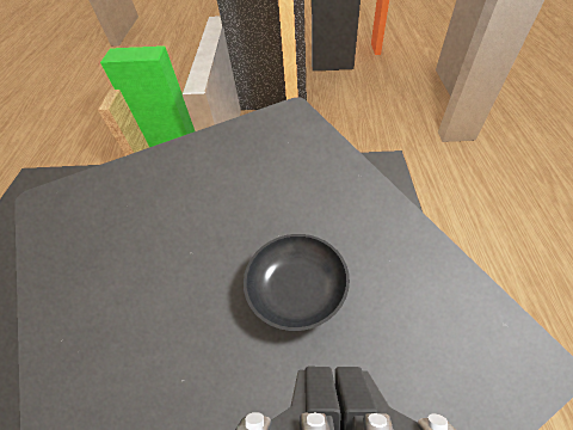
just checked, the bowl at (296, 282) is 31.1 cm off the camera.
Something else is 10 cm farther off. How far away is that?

Going by the figure you gave, it's 41.1 cm.

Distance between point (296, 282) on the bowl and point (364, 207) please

It comes to 12.2 cm.

